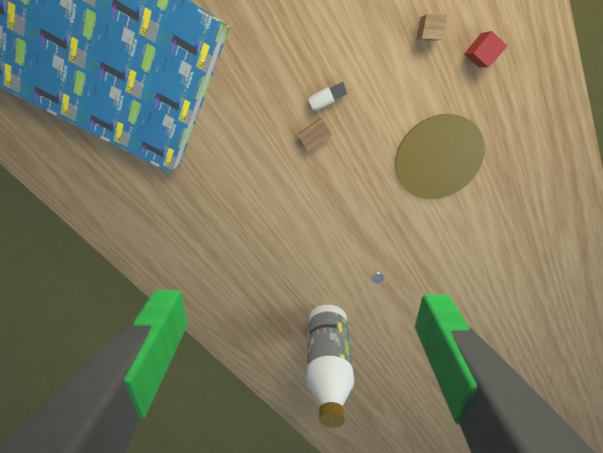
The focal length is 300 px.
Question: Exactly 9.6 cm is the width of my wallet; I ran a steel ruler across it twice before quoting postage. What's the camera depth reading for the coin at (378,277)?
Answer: 44.5 cm

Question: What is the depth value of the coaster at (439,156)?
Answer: 35.4 cm

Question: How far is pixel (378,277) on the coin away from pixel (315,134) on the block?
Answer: 23.1 cm

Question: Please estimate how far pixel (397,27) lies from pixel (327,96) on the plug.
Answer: 9.3 cm

